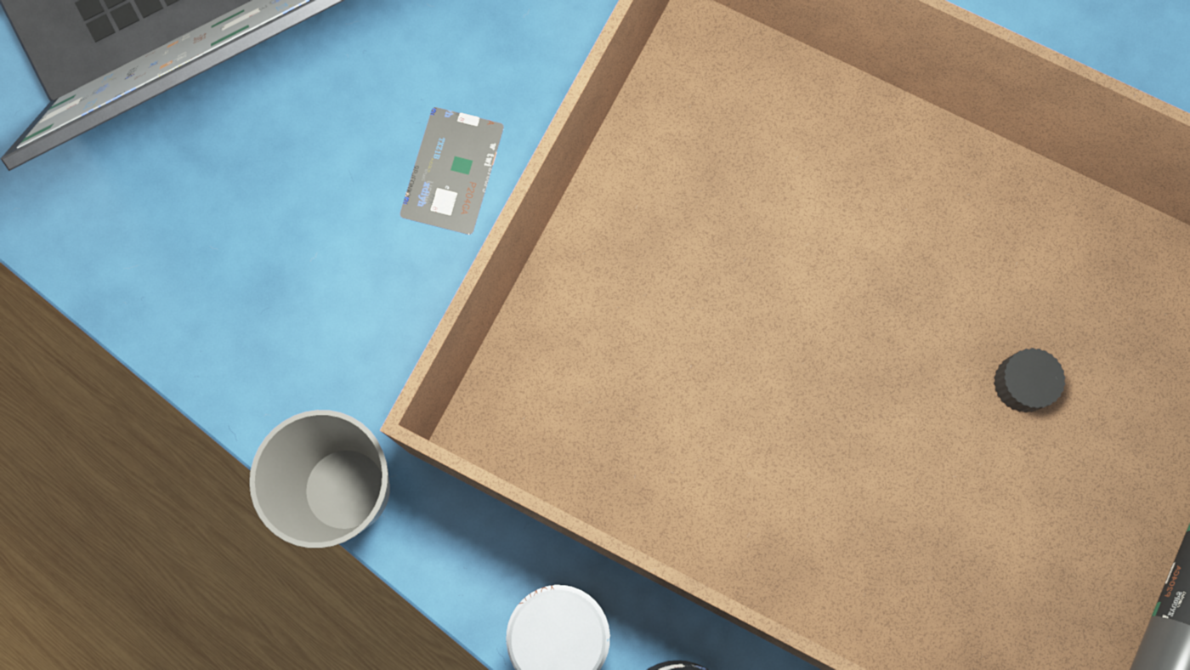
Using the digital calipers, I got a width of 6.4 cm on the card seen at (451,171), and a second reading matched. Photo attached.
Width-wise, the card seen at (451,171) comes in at 6.4 cm.
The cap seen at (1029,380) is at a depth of 98 cm.
